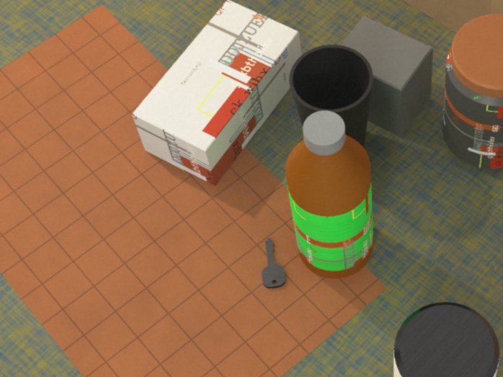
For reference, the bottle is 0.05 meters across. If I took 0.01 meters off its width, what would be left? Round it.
0.04 meters

